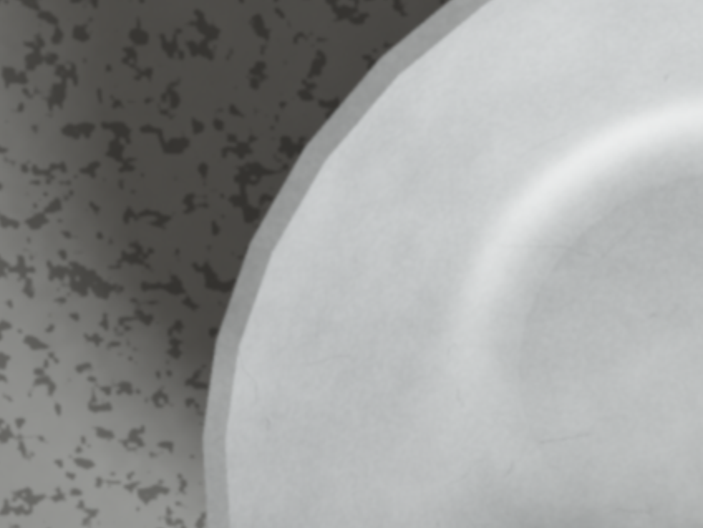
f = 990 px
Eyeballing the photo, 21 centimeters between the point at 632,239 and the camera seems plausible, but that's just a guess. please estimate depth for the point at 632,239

16.2 centimeters.

